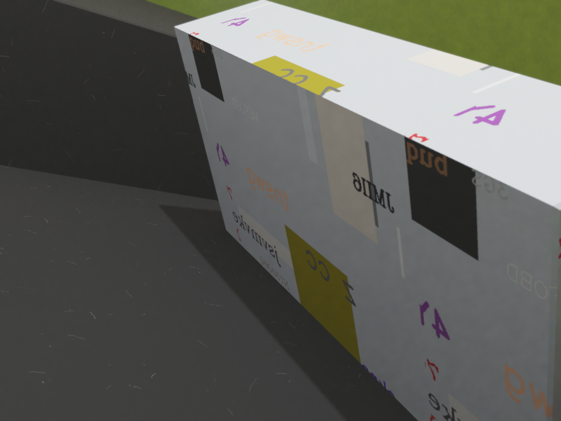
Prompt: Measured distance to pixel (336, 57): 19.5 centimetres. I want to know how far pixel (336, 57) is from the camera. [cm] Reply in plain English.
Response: Depth: 19.5 cm.

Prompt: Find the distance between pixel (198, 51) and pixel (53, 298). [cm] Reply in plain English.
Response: Straight line: 10.2 cm.

